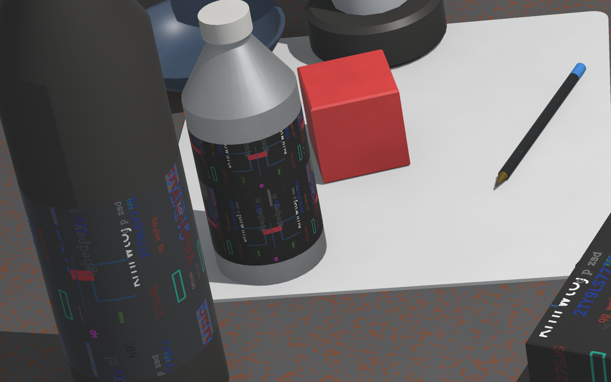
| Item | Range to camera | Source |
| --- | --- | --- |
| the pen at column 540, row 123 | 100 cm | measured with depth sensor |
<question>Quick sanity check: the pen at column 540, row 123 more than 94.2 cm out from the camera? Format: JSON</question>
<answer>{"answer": true}</answer>
